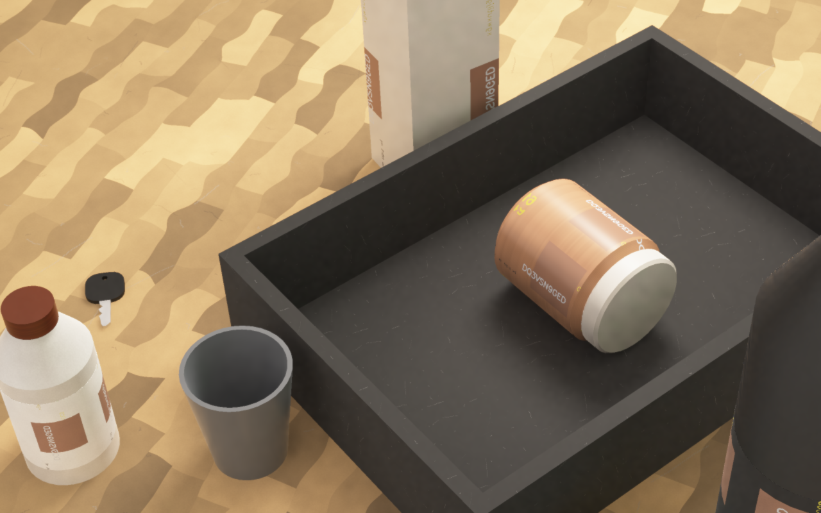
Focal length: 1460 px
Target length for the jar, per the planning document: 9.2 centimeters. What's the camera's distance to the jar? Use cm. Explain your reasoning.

Actual size: about 11.9 cm
Opposite edges: (512, 208), (656, 323)
Size in pixels = sqrt((656 - 512)^2 + (323 - 208)^2) = 184 px
Depth = focal length * actual size / size in pixels = 1460 * 11.9 / 184 = 94.4 cm
